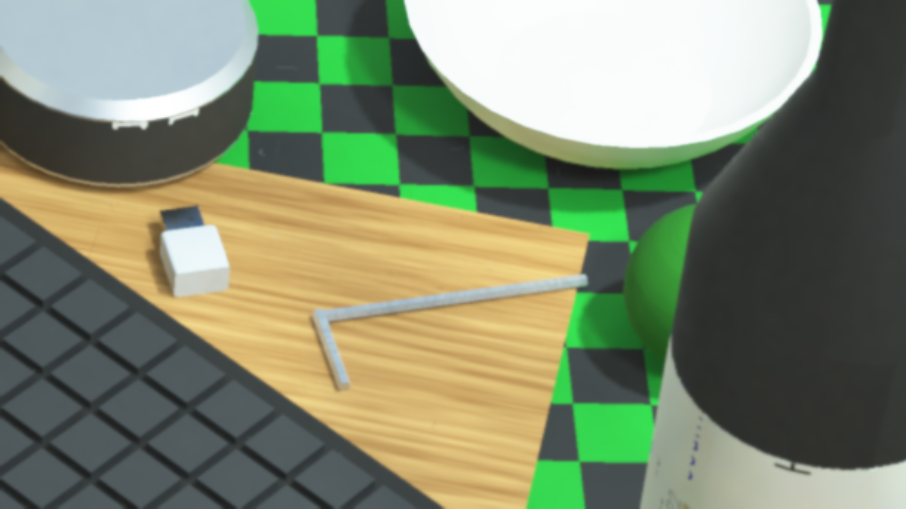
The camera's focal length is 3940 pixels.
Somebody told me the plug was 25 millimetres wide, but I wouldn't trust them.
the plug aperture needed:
18 millimetres
